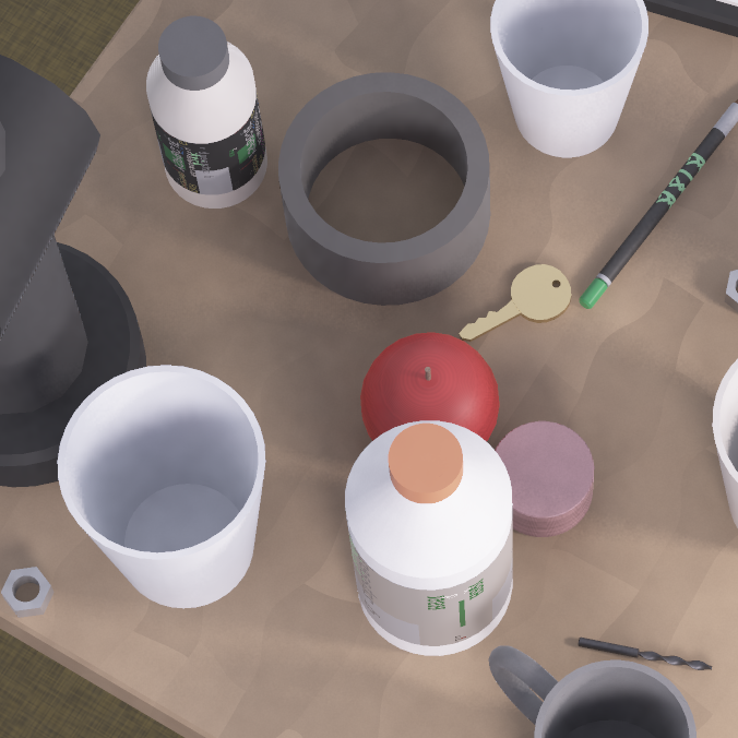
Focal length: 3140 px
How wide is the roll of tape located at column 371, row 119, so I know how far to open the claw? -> 9 cm
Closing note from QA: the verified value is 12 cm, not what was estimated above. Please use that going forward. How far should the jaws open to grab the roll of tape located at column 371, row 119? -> 12 cm
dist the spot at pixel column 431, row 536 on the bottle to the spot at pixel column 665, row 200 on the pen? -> 33 cm
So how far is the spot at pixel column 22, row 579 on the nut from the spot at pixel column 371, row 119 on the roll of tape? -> 34 cm
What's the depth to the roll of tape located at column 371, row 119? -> 186 cm
